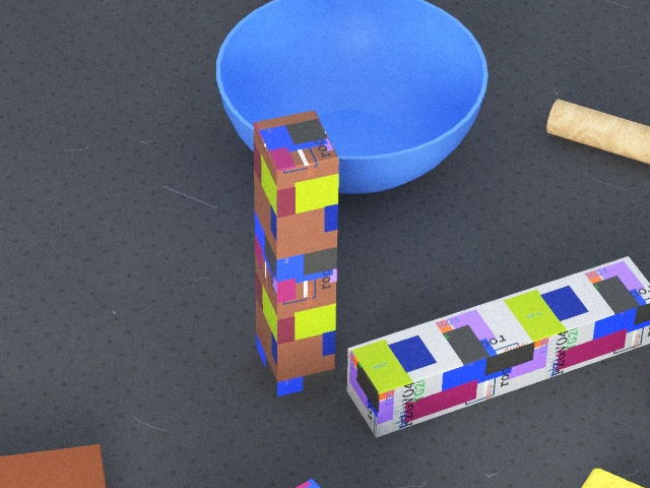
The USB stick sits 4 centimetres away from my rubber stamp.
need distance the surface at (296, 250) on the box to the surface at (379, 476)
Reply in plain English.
Straight line: 15 centimetres.

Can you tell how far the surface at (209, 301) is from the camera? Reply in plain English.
149 centimetres or so.

